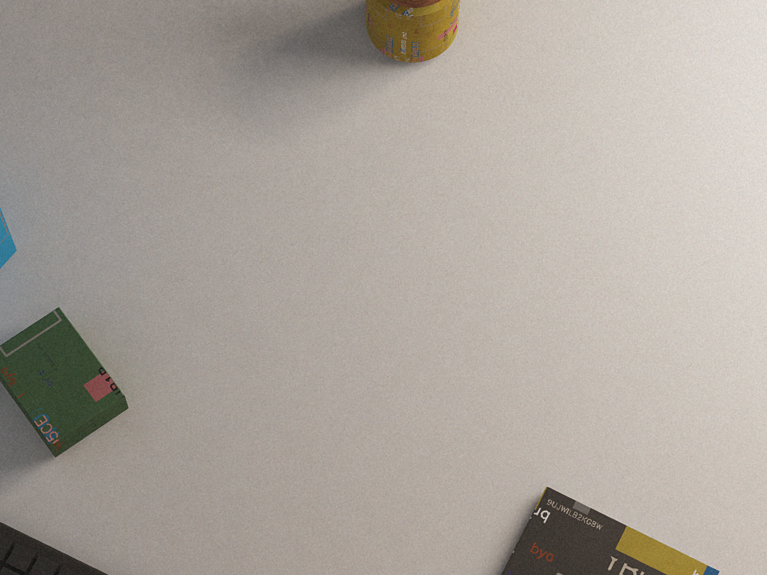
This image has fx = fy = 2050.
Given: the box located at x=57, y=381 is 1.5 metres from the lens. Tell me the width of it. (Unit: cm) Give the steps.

Distance from the camera ≈ 150.0 cm (given)
Endpoints: (20, 407), (94, 354)
Span in pixels = √((94 - 20)² + (407 - 354)²) = 91 px
Physical span = distance from the camera · span in pixels / focal length = 150.0 · 91 / 2050 = 6.7 cm
